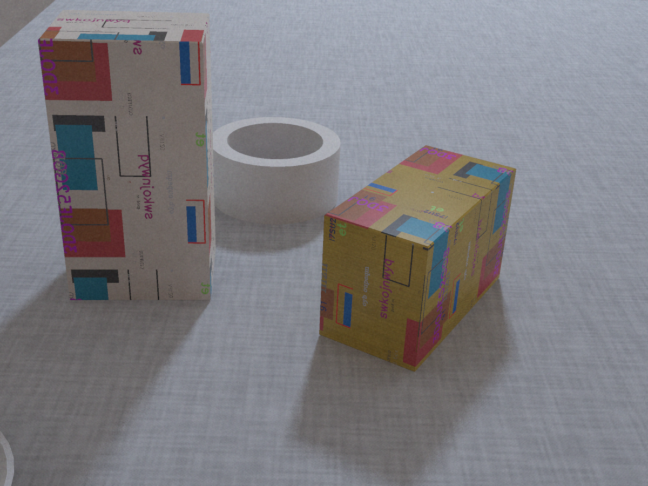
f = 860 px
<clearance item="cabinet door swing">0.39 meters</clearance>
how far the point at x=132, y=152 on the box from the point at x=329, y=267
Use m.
0.134

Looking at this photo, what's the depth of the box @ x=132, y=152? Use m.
0.507

